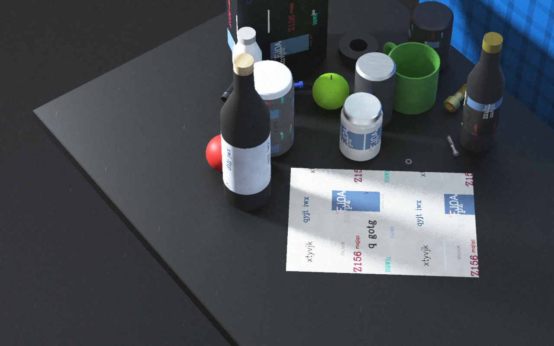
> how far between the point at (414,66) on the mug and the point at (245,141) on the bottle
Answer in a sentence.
That's roughly 0.43 metres.
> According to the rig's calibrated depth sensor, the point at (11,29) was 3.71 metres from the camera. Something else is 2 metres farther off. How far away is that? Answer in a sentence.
That comes to 5.71 metres.
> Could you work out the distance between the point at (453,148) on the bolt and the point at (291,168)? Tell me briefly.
Straight line: 0.27 metres.
